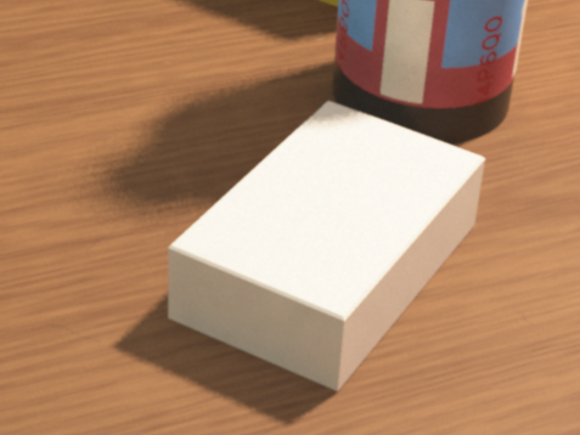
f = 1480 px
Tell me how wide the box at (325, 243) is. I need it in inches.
About 2.4 inches
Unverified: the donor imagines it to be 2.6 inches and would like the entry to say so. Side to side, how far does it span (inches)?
About 2.4 inches
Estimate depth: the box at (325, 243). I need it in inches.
About 16.1 inches
